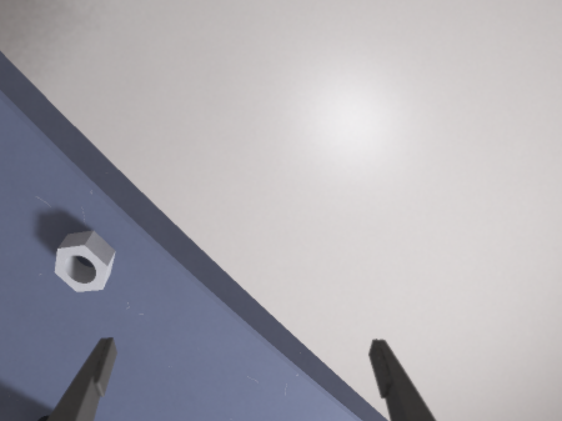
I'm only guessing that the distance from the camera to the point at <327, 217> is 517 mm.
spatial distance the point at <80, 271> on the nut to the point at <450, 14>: 985 mm
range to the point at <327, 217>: 1106 mm
